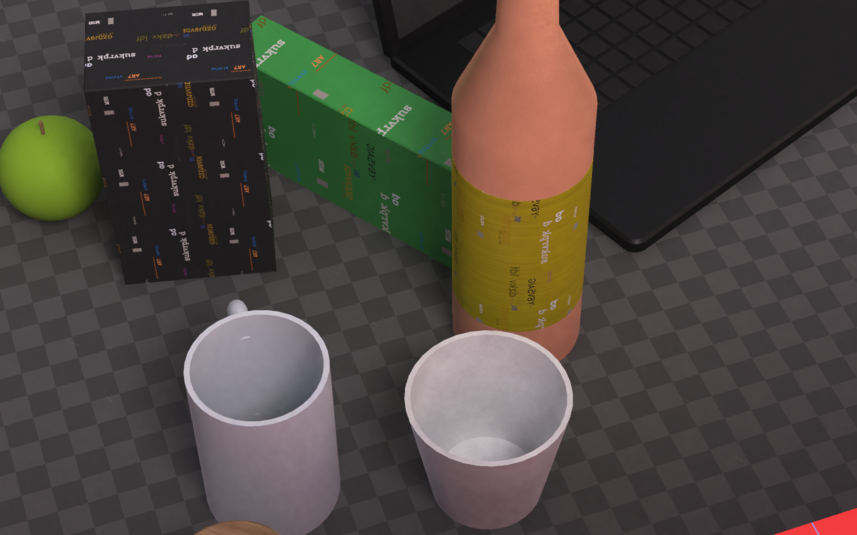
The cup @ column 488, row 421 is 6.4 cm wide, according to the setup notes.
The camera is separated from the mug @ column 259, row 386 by 76.8 cm.
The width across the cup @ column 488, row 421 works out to 6.4 cm.
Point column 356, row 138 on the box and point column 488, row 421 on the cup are 14.6 cm apart.
